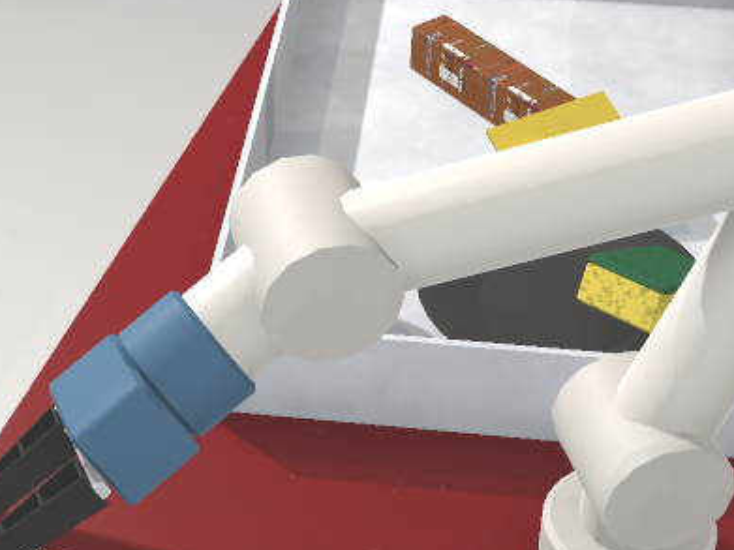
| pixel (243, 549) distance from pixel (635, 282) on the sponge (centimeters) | 31.6 |
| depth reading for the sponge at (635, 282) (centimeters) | 121.7 |
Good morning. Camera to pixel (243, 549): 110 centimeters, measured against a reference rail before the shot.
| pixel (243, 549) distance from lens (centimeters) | 110 |
